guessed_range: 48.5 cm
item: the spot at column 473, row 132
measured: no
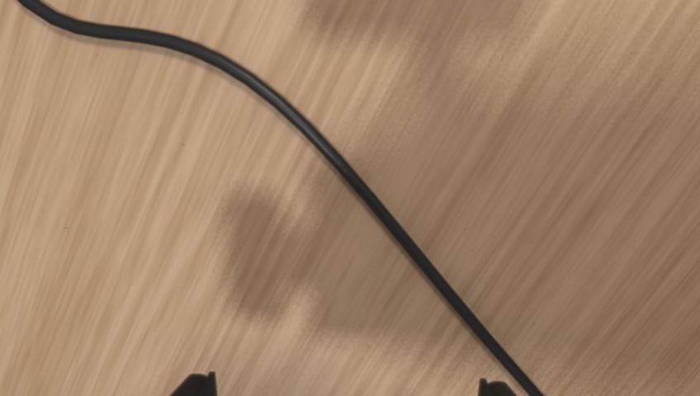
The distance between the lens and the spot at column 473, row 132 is 14.6 cm.
